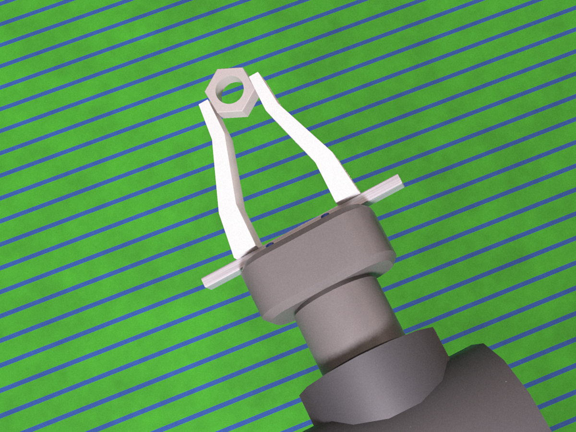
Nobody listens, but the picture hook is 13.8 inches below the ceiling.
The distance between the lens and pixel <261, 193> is 69 inches.
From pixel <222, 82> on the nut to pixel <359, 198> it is 4.2 inches.
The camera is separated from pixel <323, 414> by 26.4 inches.
